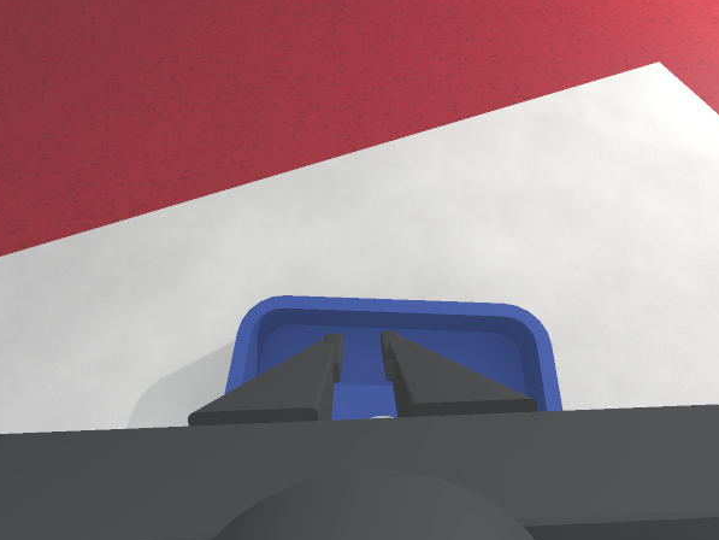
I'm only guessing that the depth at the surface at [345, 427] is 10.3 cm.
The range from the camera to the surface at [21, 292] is 21 cm.
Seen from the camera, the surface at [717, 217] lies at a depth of 21.7 cm.
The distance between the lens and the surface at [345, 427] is 7.8 cm.
